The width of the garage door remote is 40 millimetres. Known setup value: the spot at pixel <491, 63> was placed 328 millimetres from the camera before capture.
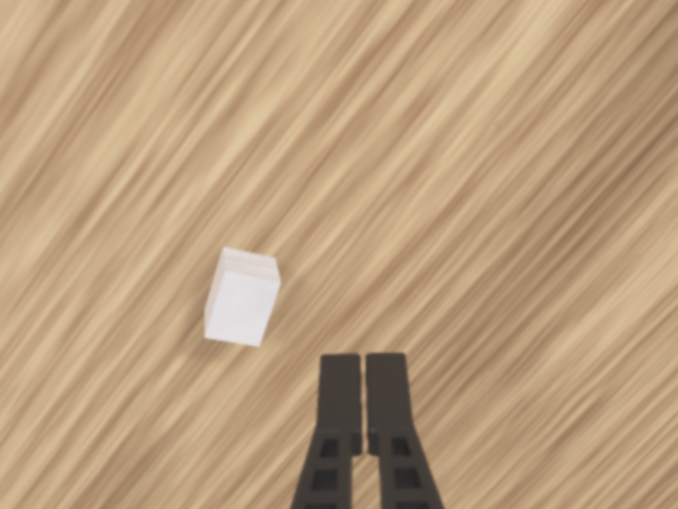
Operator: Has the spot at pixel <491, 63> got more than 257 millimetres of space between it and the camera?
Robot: Yes
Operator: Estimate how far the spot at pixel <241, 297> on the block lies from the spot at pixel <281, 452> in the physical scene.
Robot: 142 millimetres
